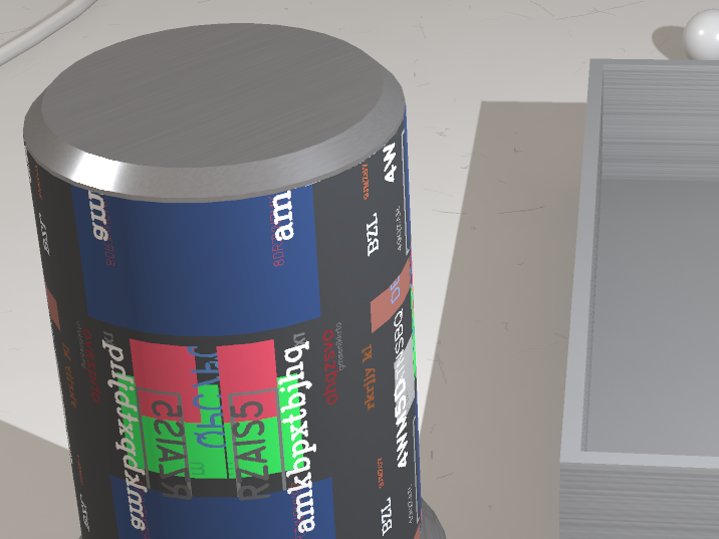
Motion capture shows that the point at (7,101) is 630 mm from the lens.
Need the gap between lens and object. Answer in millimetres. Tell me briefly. The camera sees the point at (7,101) at a depth of 630 millimeters.
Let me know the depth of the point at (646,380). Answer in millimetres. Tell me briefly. The point at (646,380) is at a depth of 466 millimeters.
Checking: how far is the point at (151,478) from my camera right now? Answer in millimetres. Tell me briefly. The depth of the point at (151,478) is 330 millimeters.
